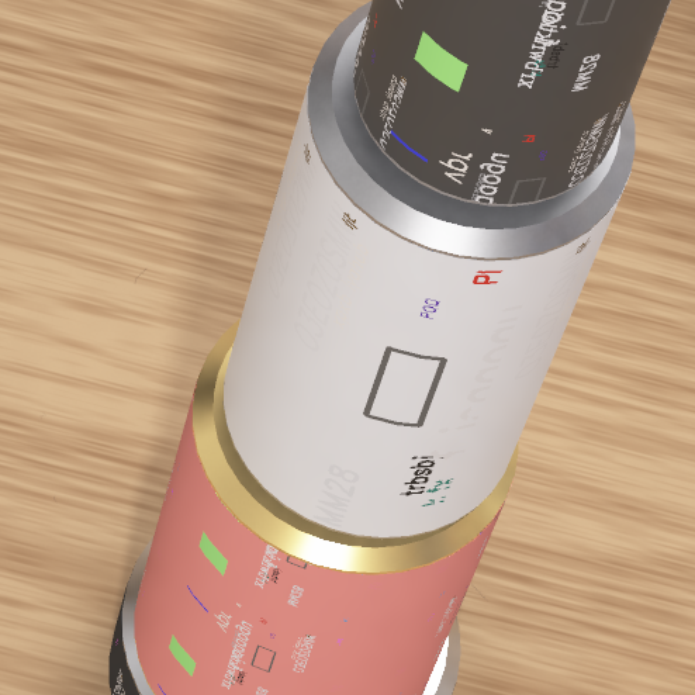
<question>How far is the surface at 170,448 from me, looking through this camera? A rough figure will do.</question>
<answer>104 centimetres</answer>
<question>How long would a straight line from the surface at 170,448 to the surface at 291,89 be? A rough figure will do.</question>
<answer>12 centimetres</answer>
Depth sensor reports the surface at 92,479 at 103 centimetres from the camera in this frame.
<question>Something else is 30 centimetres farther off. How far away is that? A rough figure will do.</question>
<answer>133 centimetres</answer>
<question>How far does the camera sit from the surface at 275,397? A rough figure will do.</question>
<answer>84 centimetres</answer>
